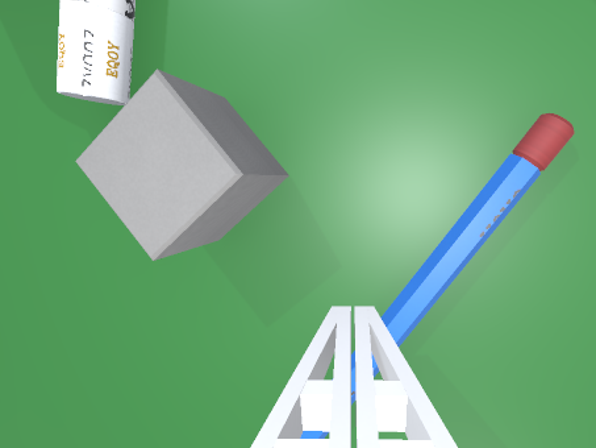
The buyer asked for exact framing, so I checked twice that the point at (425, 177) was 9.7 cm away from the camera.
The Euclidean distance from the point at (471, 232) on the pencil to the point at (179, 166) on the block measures 7.2 cm.
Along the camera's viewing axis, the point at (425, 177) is 9.7 cm out.
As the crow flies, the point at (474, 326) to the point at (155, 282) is 10.3 cm.
